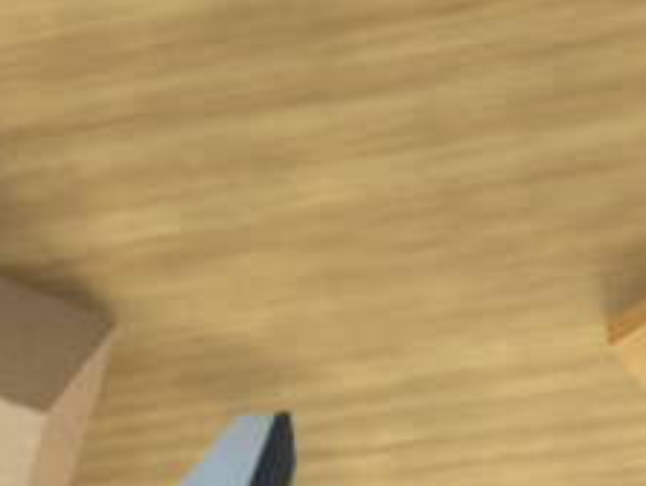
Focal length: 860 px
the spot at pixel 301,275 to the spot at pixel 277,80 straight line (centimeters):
7
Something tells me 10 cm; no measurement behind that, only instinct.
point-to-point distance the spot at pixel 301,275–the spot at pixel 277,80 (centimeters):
7
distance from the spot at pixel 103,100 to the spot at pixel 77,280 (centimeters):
7
